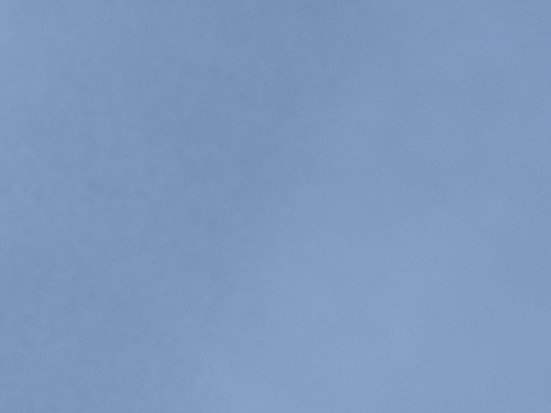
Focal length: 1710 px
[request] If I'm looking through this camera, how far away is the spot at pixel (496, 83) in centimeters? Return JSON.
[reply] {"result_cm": 48.1}
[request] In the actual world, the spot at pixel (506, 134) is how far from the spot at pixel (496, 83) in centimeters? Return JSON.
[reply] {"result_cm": 1.7}
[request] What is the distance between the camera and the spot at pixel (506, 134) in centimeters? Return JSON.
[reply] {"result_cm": 47.3}
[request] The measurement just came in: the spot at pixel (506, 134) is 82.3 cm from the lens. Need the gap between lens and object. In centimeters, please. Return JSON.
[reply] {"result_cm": 82.3}
